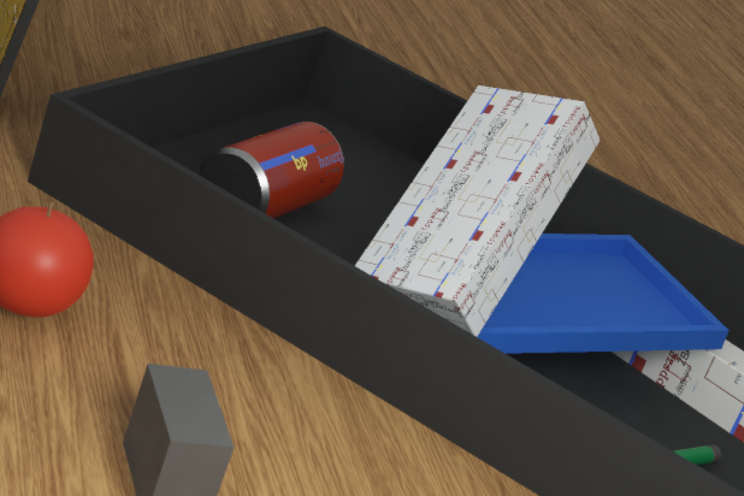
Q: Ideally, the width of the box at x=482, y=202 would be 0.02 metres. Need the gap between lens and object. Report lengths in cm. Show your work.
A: Real span ≈ 10.3 cm
Edges: (429, 158), (543, 230)
Span in the image = √((543 - 429)² + (230 - 158)²) = 135 px
Focal length ≈ 1730 px
Distance from the camera = focal length · real span / span in the image = 1730 · 10.3 / 135 = 132.0 cm
